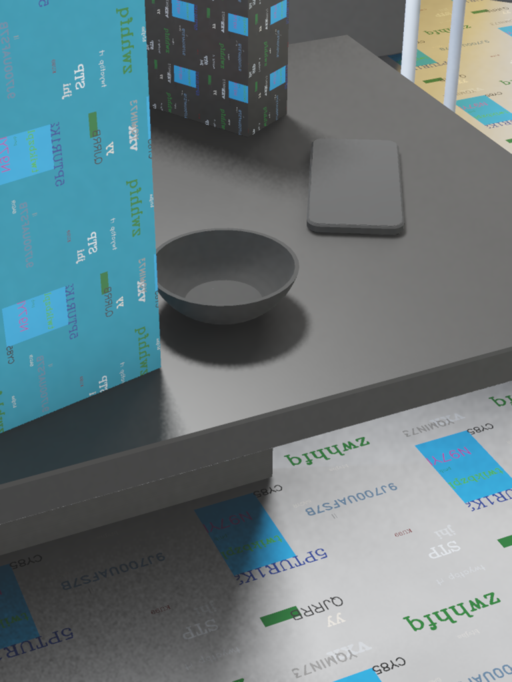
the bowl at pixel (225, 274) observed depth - 94.3 centimeters
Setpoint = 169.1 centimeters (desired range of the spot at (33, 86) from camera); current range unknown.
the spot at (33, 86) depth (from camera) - 69.9 centimeters
